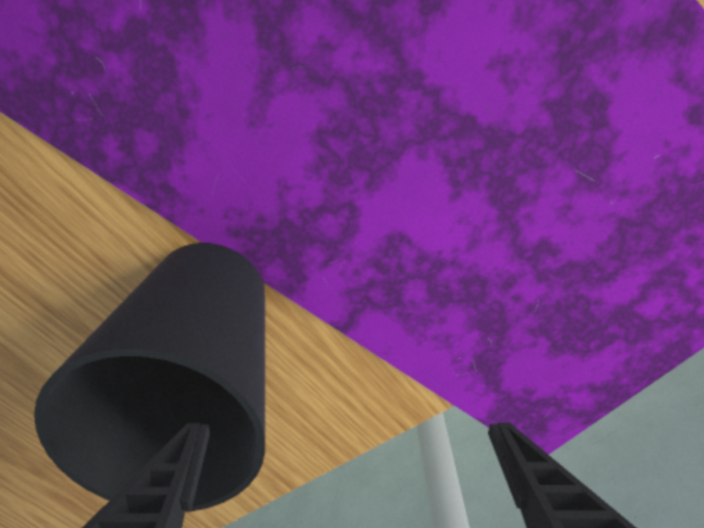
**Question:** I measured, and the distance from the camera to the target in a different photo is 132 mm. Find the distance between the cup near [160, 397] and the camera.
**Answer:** about 256 mm

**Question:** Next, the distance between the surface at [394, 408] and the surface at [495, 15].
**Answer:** about 224 mm

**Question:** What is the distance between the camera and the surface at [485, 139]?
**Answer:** about 252 mm

